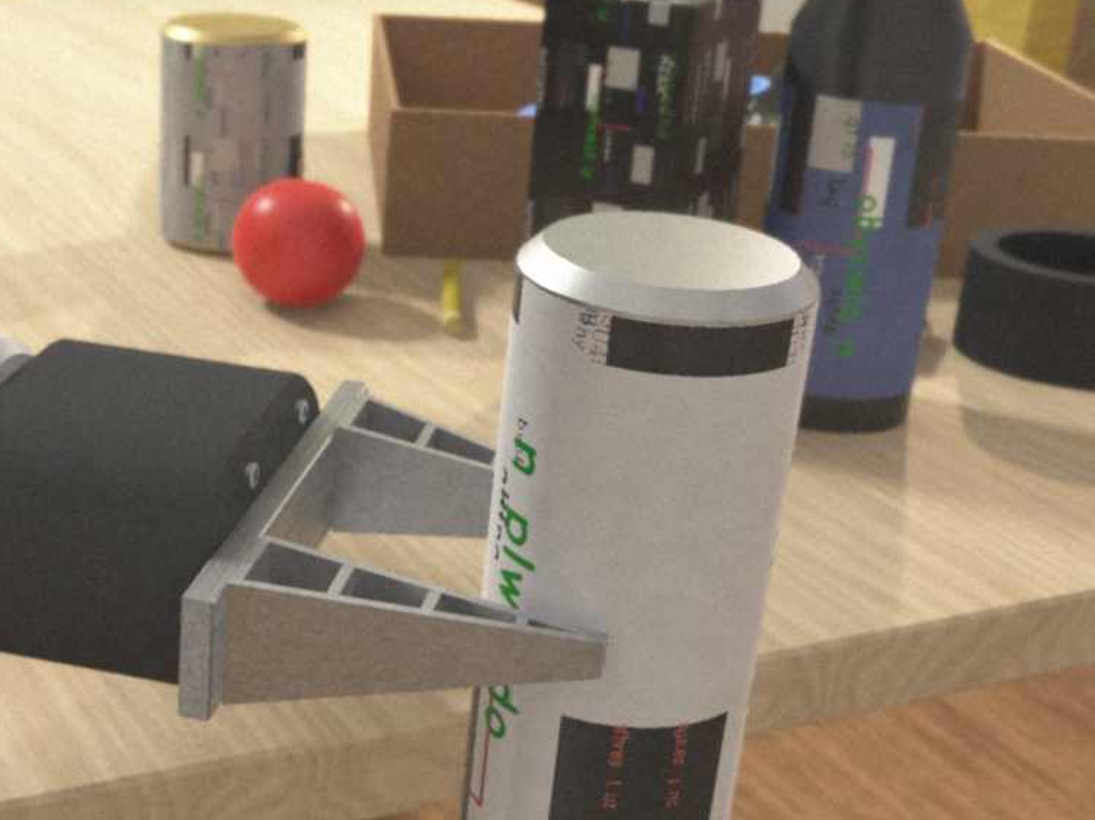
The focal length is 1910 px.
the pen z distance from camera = 88.4 cm
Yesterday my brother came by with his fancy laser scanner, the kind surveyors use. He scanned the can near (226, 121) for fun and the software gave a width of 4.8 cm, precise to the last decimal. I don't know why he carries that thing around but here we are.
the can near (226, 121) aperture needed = 4.8 cm
